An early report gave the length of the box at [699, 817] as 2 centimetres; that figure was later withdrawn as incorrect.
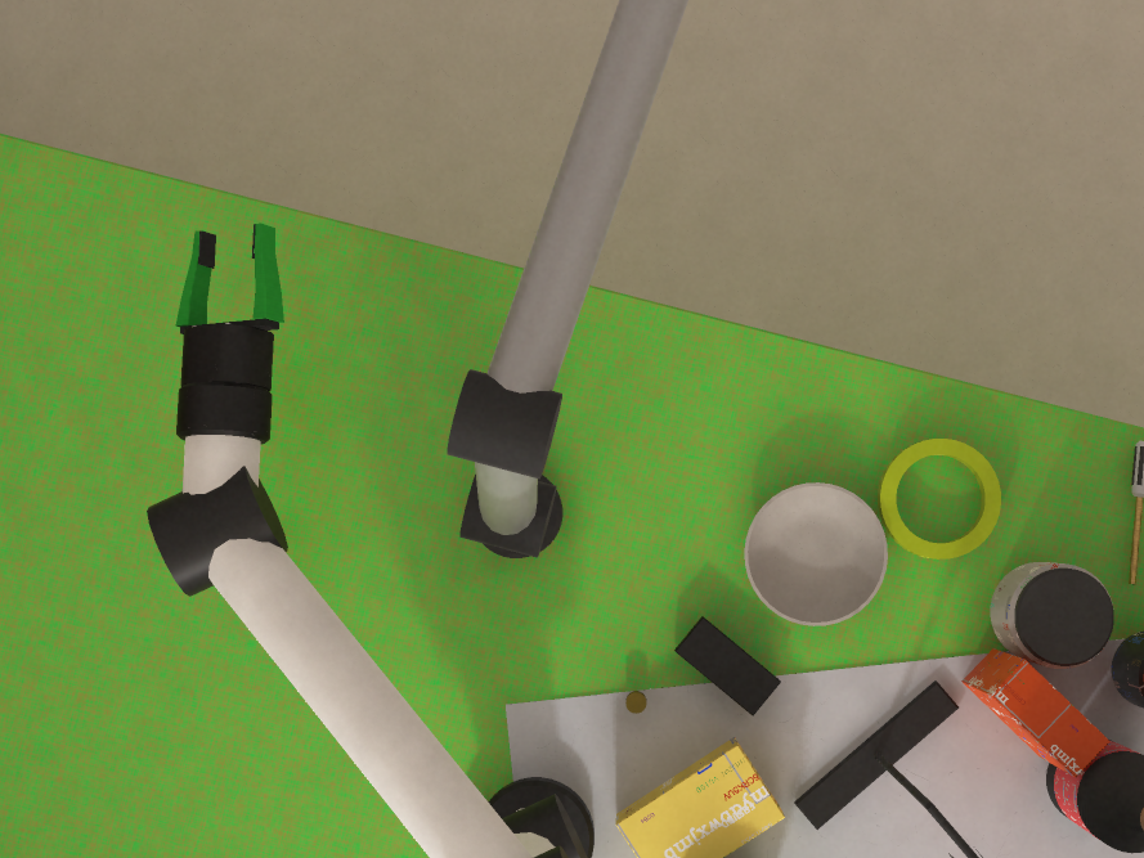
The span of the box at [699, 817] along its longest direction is 12 centimetres.
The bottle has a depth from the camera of 187 centimetres.
